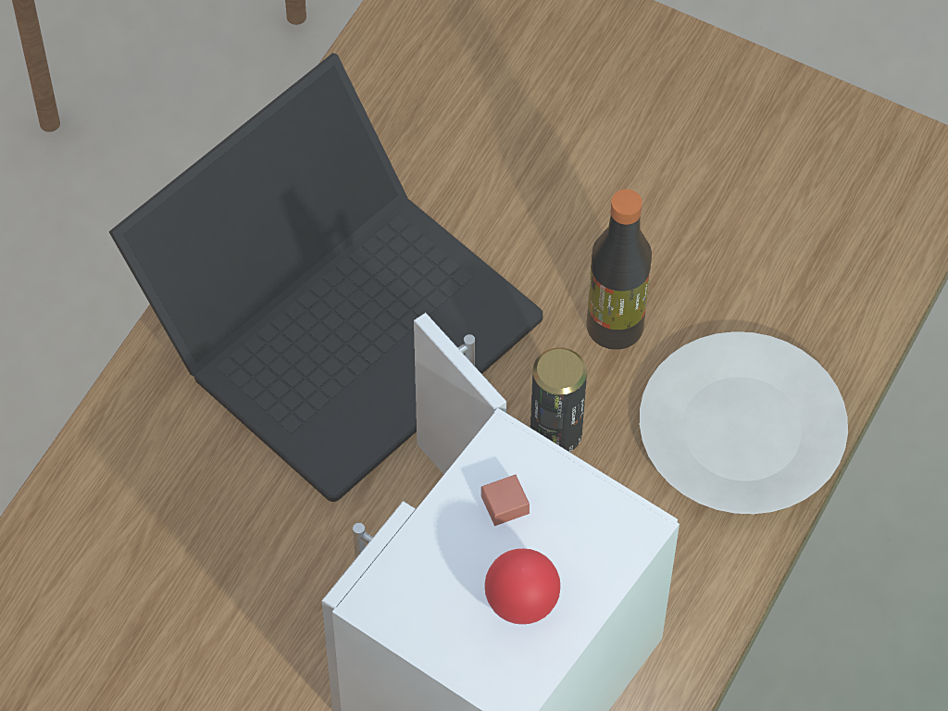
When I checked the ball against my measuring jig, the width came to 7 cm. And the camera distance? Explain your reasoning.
True span = 7.0 cm (from the question)
Edge pixels: (485, 591), (559, 581)
Span in pixels = √((559 − 485)² + (591 − 581)²) = 75 px
Focal length ≈ 2780 px
Depth = focal length × true span / span in pixels = 2780 × 7.0 / 75 = 259.5 cm
